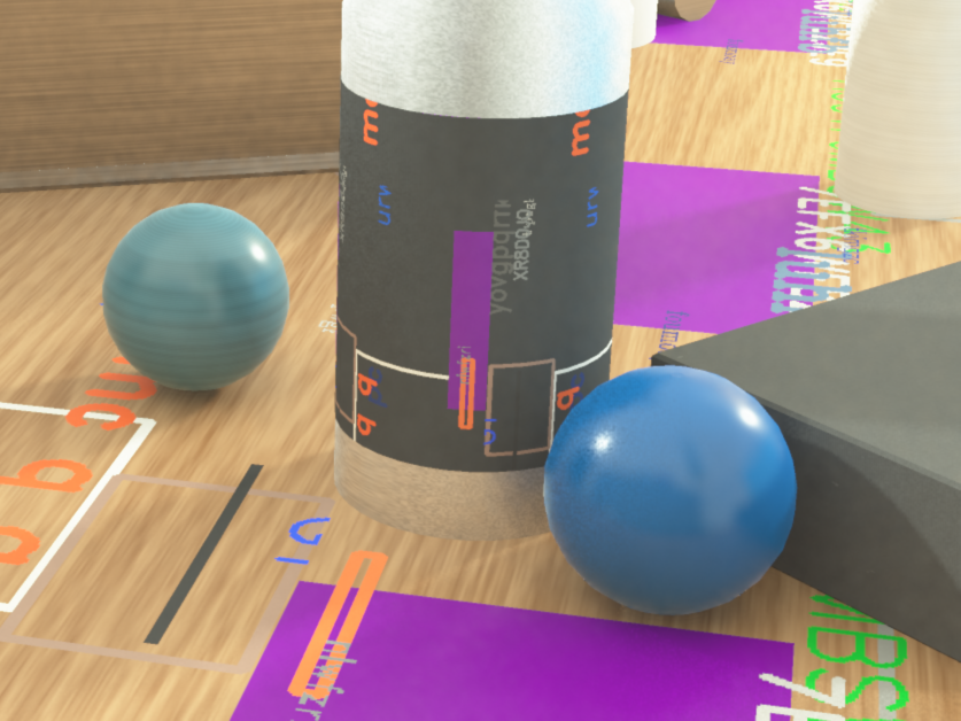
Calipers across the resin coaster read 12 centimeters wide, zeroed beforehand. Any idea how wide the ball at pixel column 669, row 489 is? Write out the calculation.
Distance ~ 39.3 cm
Endpoints: (543, 490), (796, 490)
Size in the image = 796 - 543 = 253 px
Focal length ~ 2190 px
Real size = distance * size in the image / focal length = 39.3 * 253 / 2190 = 4.5 cm
